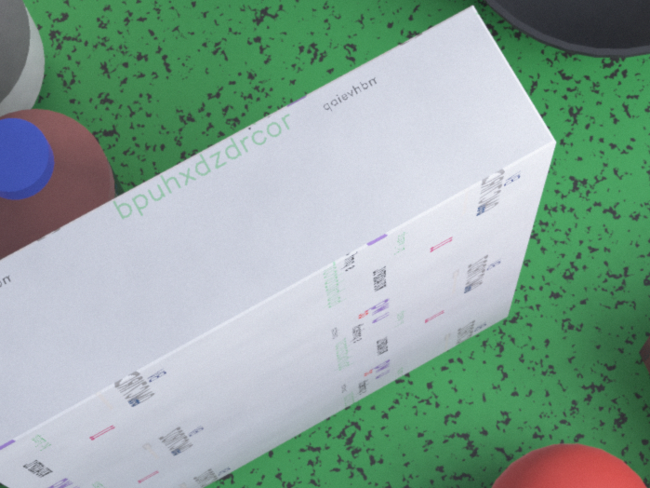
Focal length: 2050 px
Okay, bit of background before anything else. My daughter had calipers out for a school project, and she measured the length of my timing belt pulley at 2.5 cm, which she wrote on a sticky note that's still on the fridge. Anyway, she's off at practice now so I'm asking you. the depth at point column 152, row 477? 83.5 cm
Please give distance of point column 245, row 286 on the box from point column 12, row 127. 20.2 cm
